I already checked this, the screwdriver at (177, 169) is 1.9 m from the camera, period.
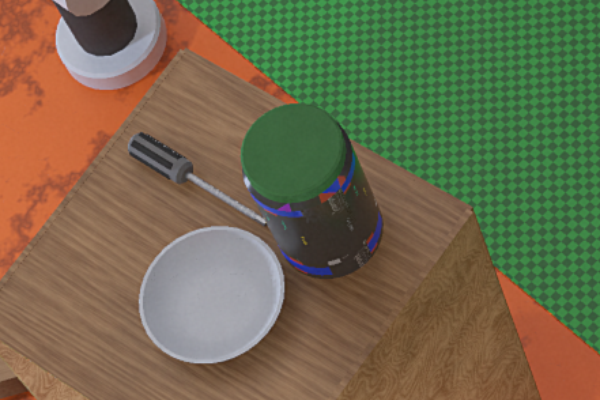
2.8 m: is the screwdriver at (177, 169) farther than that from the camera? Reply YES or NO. NO.
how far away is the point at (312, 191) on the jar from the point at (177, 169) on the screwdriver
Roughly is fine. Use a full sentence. The straight-line distance between the point at (177, 169) on the screwdriver and the point at (312, 191) on the jar is 0.2 m.
